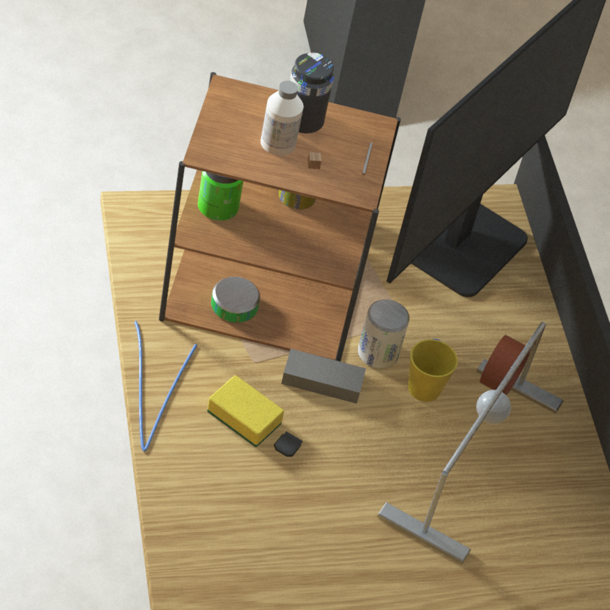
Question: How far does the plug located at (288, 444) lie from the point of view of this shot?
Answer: around 3.02 m

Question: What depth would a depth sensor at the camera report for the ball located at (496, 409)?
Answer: around 2.94 m

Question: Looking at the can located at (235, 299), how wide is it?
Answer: around 0.08 m

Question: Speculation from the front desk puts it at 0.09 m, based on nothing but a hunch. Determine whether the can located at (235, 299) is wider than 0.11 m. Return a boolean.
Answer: false

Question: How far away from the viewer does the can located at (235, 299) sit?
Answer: around 3.17 m

